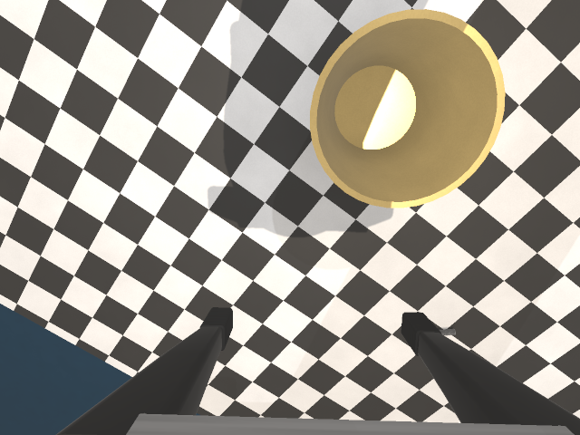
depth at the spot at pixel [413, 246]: 24 cm
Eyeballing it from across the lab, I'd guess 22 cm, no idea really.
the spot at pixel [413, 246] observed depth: 24 cm
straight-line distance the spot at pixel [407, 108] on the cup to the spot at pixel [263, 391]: 27 cm
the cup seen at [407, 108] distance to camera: 21 cm
